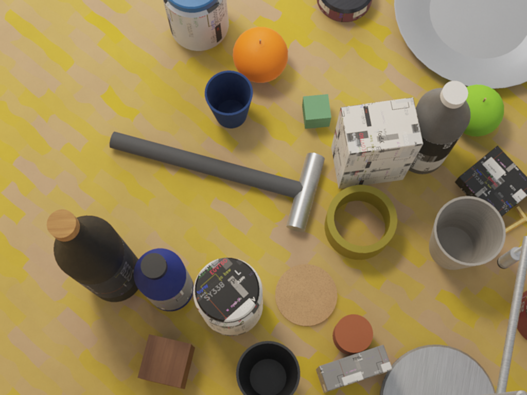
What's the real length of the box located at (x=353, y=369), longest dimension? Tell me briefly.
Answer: Roughly 0.09 metres.
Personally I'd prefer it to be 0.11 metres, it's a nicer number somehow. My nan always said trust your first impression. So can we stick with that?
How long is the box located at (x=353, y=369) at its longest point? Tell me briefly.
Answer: Roughly 0.09 metres at its longest.
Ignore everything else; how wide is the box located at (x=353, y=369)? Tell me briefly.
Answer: About 0.033 metres across.
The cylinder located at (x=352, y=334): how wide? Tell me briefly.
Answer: I'd say 0.054 metres.
